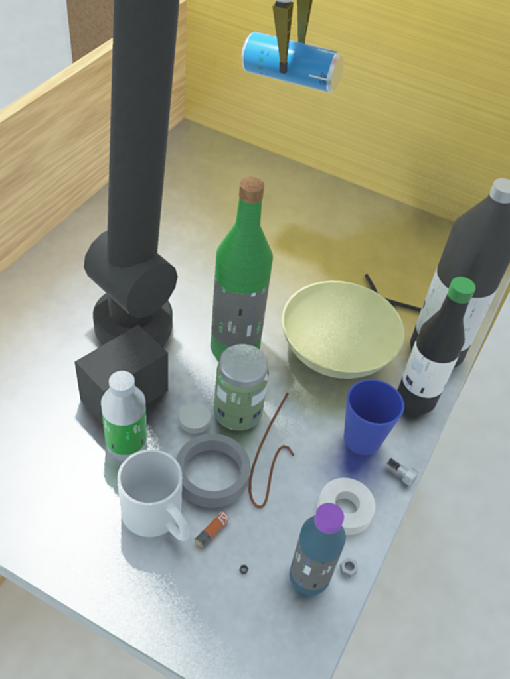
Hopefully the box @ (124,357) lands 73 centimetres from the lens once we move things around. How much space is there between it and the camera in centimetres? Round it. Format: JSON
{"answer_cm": 98}
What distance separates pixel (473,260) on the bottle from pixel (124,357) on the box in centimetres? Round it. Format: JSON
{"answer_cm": 47}
